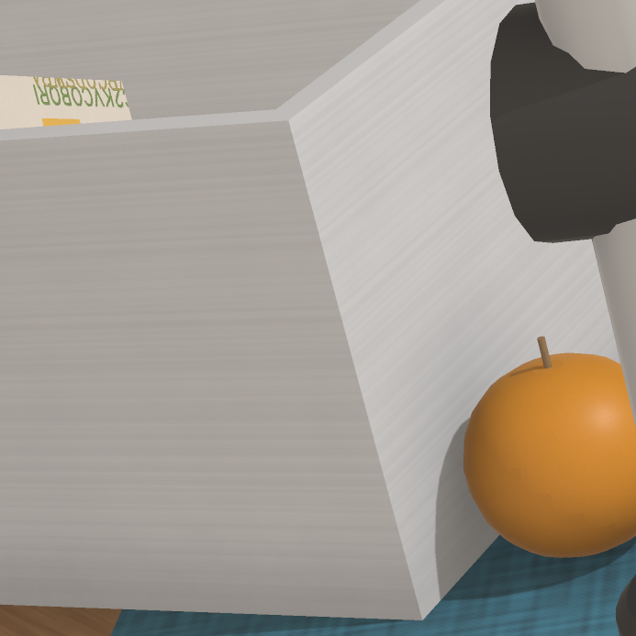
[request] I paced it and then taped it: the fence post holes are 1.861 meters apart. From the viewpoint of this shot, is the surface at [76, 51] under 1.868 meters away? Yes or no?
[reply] yes
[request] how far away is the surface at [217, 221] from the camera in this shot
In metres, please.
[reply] 0.911 meters
